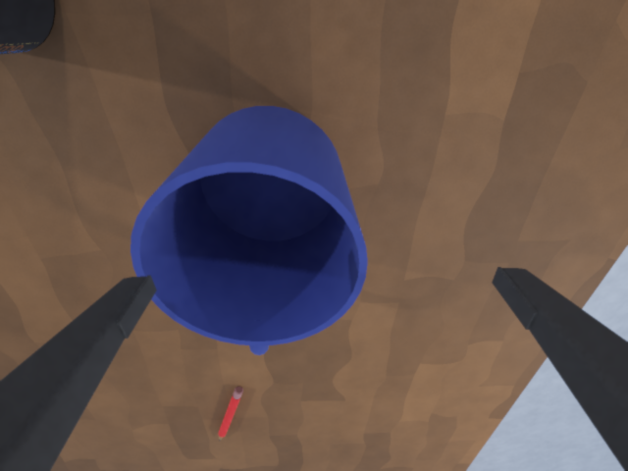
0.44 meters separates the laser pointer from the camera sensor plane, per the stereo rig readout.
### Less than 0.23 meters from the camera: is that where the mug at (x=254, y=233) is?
yes

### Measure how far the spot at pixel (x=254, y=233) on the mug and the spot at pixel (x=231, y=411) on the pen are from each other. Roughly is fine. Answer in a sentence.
The distance from the spot at pixel (x=254, y=233) on the mug to the spot at pixel (x=231, y=411) on the pen is 0.21 meters.

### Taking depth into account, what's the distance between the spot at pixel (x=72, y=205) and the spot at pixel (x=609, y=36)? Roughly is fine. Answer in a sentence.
As the crow flies, the spot at pixel (x=72, y=205) to the spot at pixel (x=609, y=36) is 0.3 meters.

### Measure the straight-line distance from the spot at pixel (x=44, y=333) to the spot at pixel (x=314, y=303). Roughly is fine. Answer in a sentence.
As the crow flies, the spot at pixel (x=44, y=333) to the spot at pixel (x=314, y=303) is 0.24 meters.

